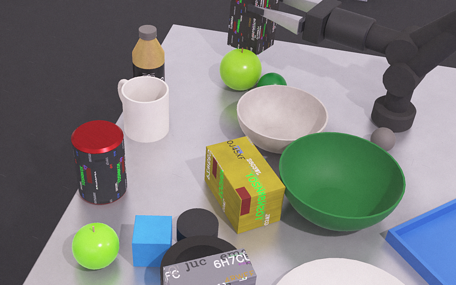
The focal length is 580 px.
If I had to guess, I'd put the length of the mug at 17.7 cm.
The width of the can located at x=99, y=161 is 7.2 cm.
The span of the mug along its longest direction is 11.4 cm.
